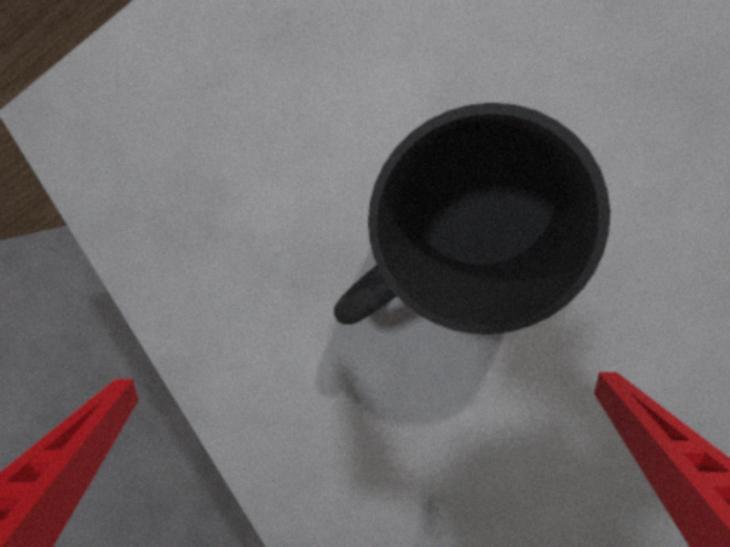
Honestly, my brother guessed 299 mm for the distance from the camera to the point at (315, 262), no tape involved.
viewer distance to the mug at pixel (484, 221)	209 mm
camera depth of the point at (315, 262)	239 mm
